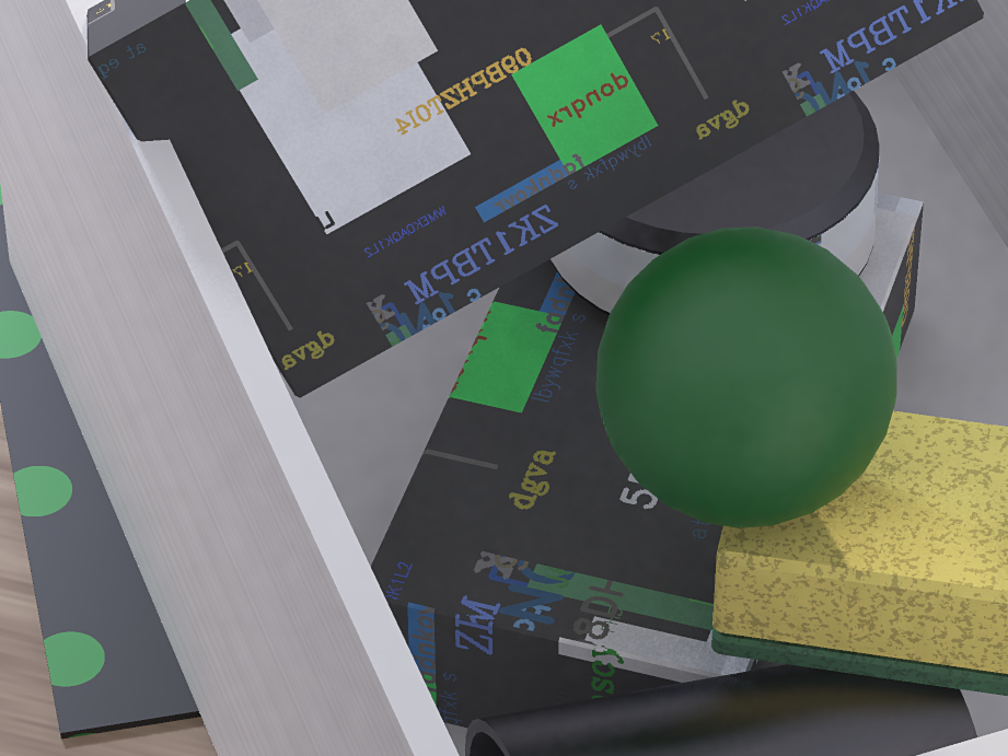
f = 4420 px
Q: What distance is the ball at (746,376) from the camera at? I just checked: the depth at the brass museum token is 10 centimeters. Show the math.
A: True span ≈ 6.5 cm
Endpoints: (597, 377), (895, 377)
Span in the image = 895 - 597 = 298 px
Depth = focal length · true span / span in the image = 4420 · 6.5 / 298 = 96.4 cm
